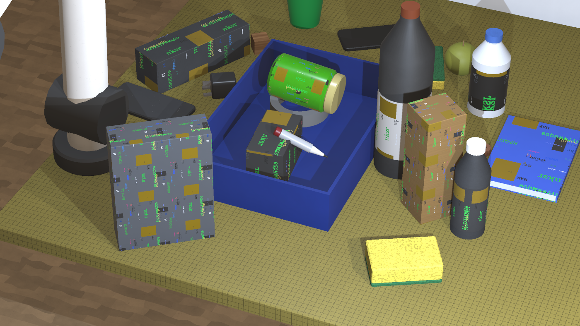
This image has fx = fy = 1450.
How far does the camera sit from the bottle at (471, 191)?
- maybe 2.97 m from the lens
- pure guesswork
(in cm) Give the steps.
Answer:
True size ≈ 5.4 cm
Endpoints: (453, 186), (489, 190)
Size in the image = √((489 - 453)² + (190 - 186)²) = 36 px
Distance = focal length · true size / size in the image = 1450 · 5.4 / 36 = 217.5 cm
